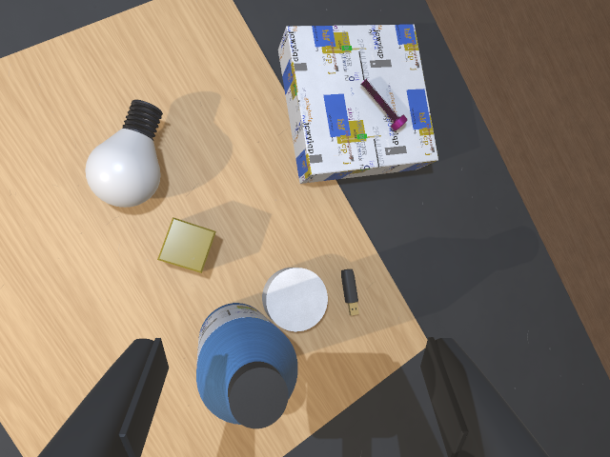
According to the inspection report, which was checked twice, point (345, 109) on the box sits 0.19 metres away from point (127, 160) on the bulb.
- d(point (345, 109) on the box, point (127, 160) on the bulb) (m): 0.19
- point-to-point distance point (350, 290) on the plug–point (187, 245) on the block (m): 0.16
